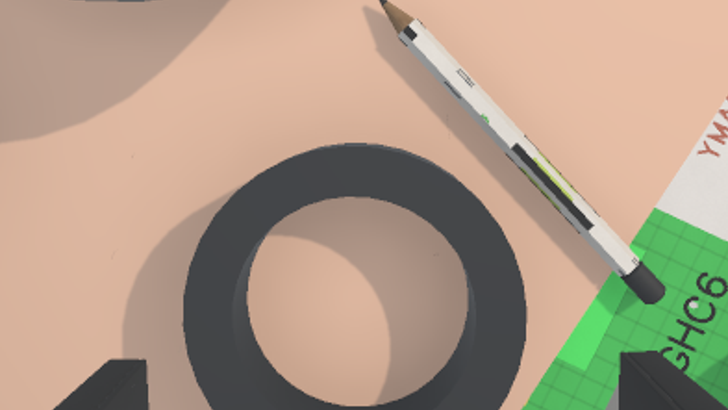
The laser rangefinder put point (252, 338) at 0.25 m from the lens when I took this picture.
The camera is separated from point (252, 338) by 0.25 m.
